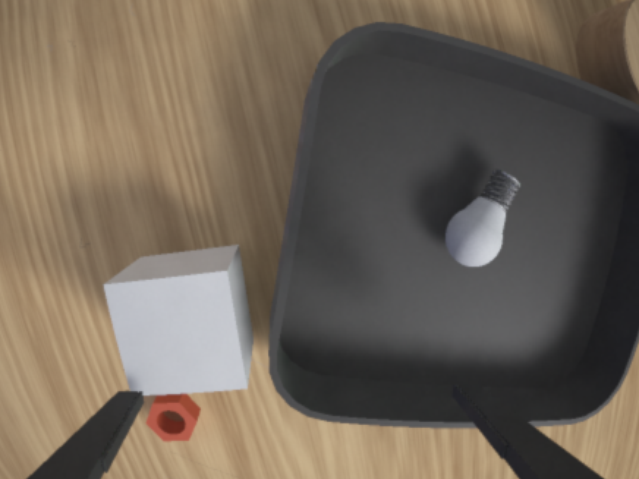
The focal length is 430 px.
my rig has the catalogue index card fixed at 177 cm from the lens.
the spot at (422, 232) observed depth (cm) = 16
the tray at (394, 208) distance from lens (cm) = 16
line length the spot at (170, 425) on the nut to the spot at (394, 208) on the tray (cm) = 13
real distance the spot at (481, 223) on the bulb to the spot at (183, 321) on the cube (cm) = 10
